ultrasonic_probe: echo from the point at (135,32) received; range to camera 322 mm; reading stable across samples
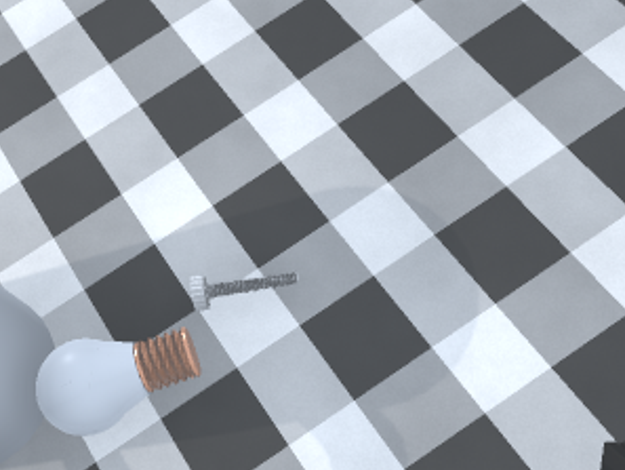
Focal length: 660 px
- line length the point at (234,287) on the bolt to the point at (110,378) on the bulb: 61 mm
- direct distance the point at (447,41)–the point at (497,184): 74 mm
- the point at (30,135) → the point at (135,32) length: 73 mm
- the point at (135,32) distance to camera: 322 mm
